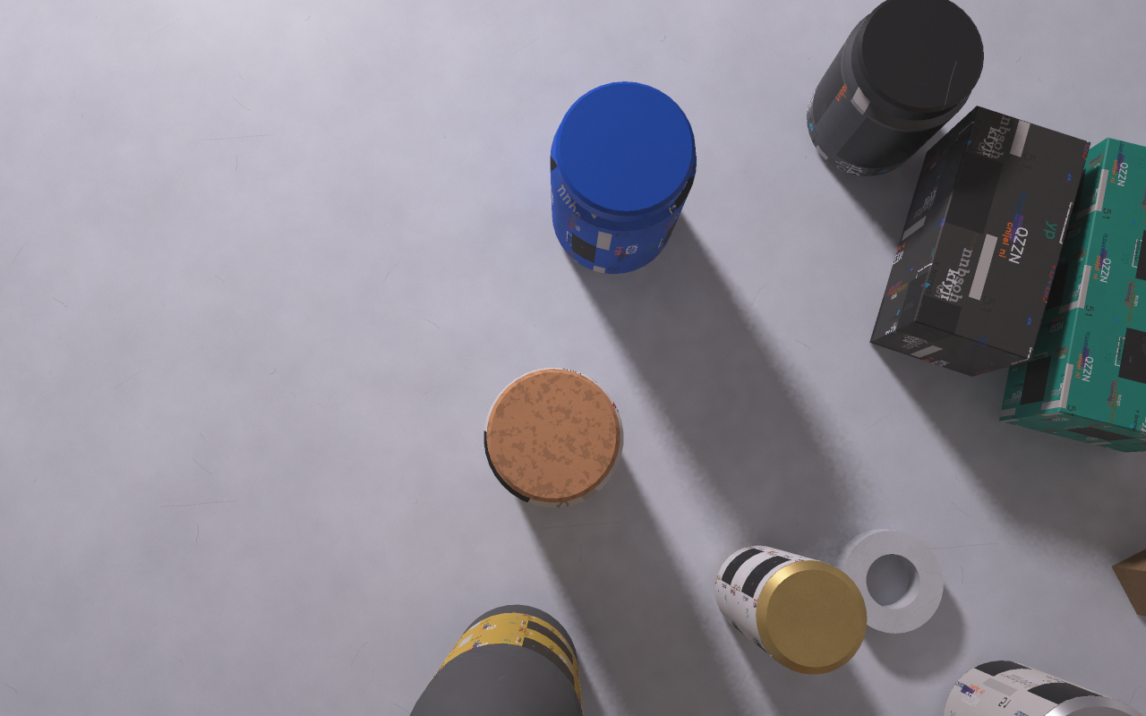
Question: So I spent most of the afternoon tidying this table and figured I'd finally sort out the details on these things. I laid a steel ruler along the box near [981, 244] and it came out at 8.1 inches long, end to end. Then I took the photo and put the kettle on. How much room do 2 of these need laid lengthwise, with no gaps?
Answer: 16.2 inches

